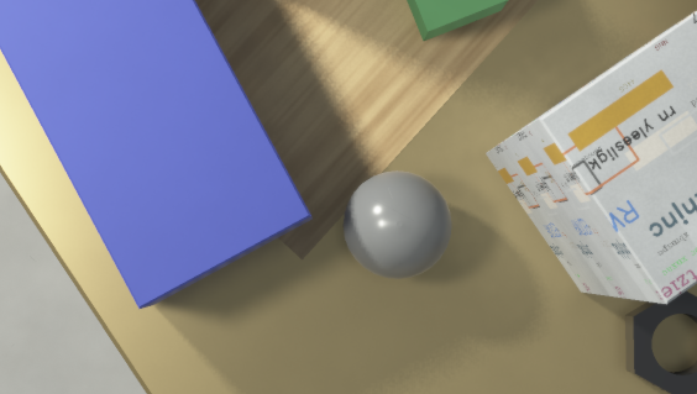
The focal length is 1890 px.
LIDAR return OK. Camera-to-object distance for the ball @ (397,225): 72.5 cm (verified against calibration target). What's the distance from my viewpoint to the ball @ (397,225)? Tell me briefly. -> The answer is 72.5 cm.
